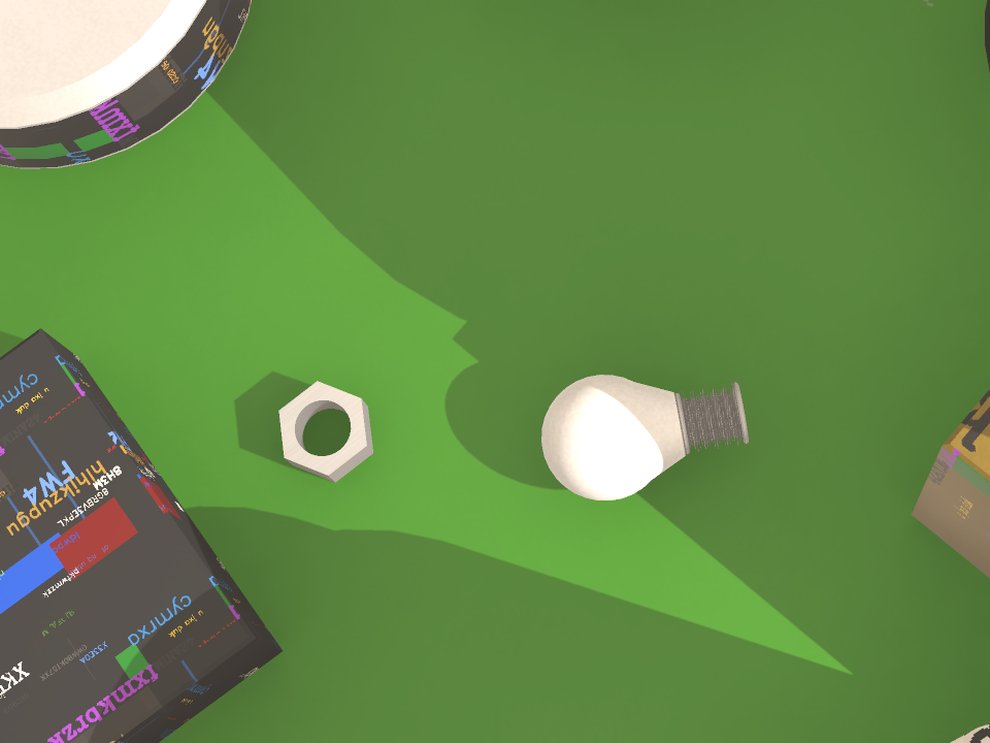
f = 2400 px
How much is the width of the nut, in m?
Something like 0.018 m.
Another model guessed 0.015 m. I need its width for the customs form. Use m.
I'd say 0.018 m.
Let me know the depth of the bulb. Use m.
It's about 0.437 m away.
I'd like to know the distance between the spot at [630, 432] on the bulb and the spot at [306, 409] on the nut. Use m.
I get 0.065 m.
